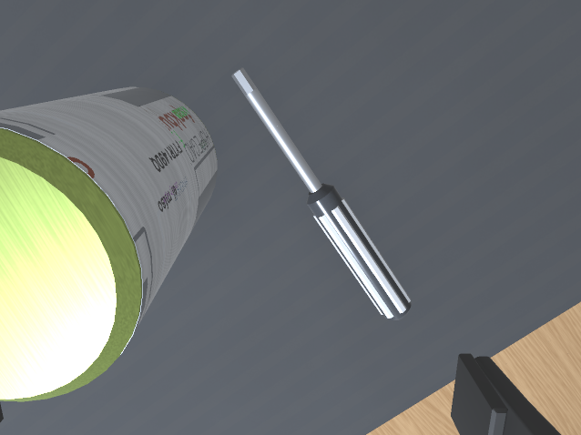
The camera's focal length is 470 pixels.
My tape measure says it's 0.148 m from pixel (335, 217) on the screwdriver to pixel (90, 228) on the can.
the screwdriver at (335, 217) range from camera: 0.241 m.
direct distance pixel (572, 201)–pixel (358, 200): 0.116 m.
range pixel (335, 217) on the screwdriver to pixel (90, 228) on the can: 0.148 m.
